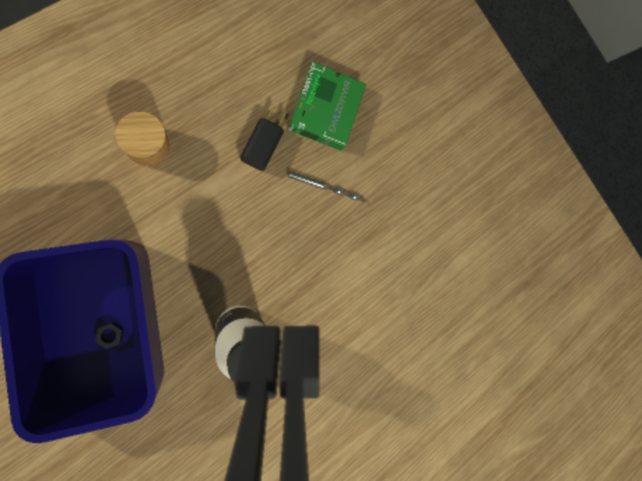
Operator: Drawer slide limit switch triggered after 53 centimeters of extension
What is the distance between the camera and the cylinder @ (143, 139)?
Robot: 39.4 centimeters
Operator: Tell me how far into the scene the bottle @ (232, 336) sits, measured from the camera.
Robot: 34.5 centimeters
